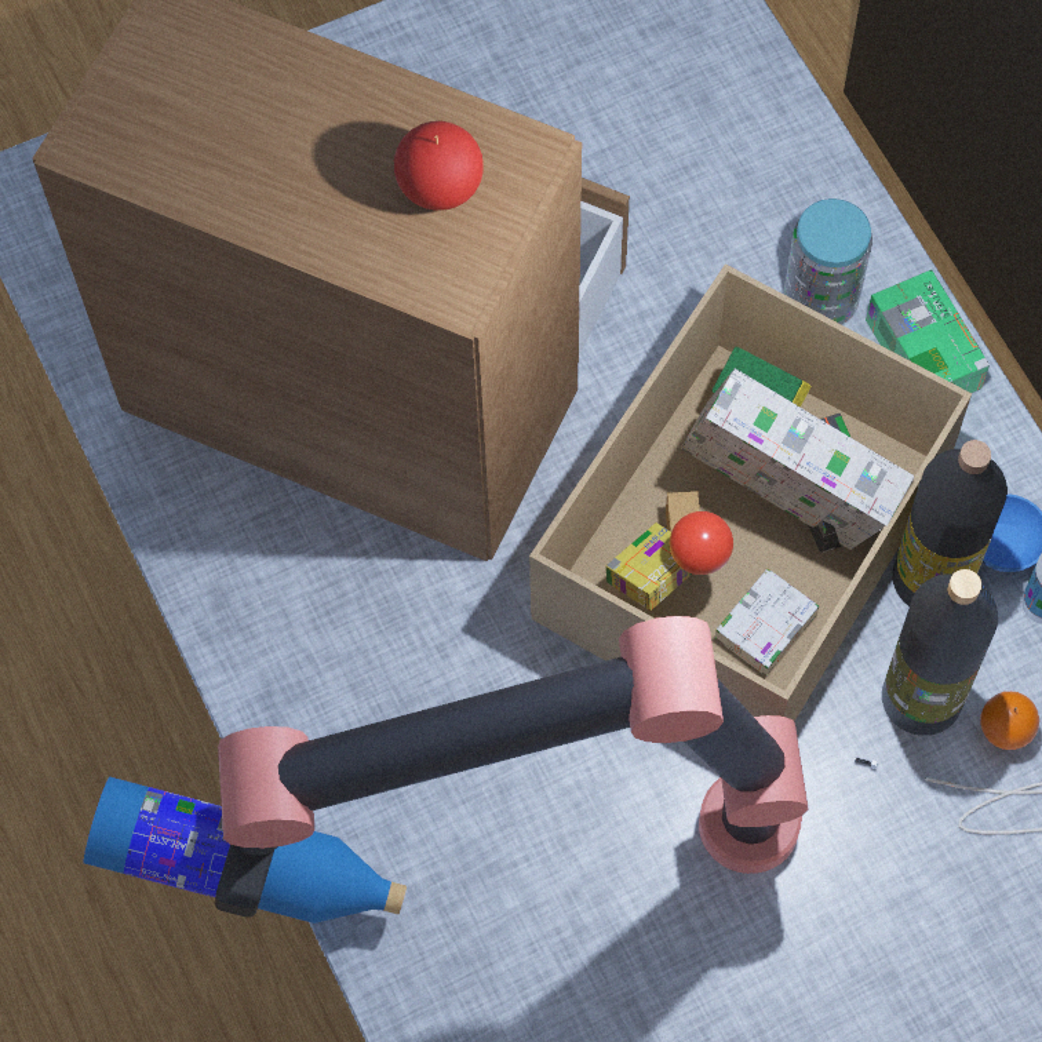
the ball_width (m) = 0.06
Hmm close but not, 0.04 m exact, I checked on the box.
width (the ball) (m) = 0.04
